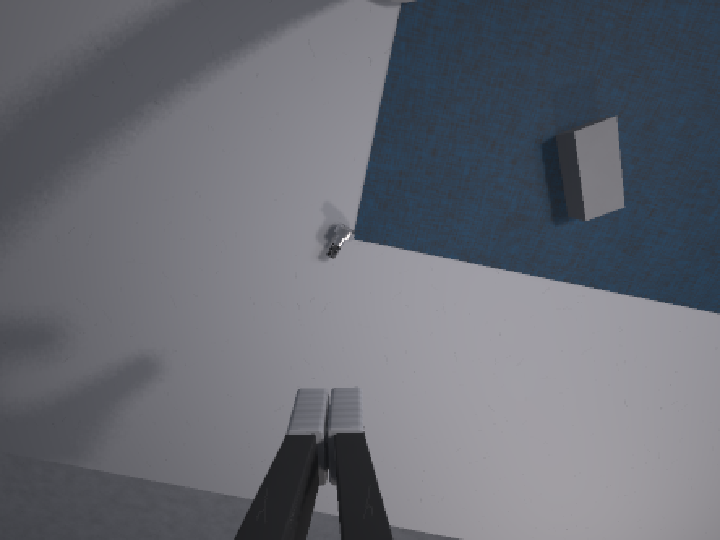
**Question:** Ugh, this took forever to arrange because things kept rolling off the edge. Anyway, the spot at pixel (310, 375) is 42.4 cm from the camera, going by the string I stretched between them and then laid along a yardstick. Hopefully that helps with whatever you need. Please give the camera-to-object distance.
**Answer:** 42.4 cm

